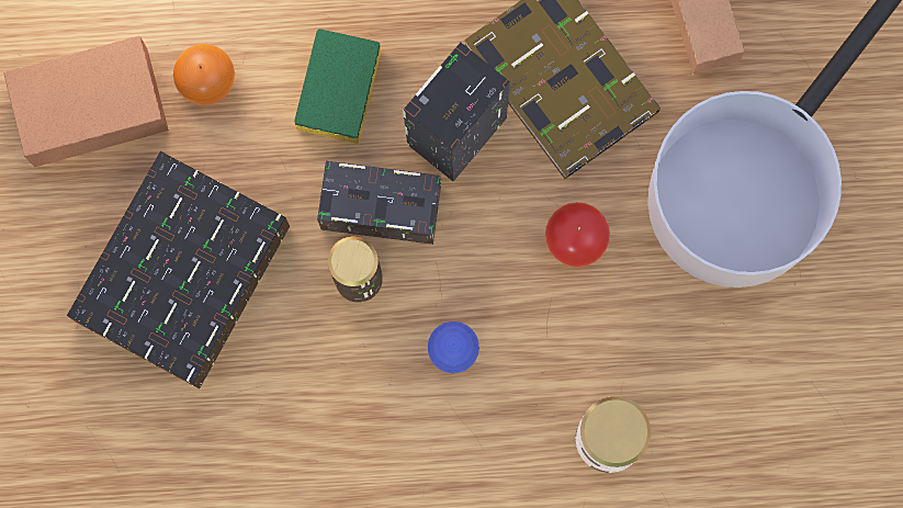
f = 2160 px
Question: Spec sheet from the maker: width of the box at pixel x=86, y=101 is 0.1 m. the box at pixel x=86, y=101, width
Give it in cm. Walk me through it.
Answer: Real size = 10.0 cm (given)
No estimate is needed, so the answer is 10.0 cm.
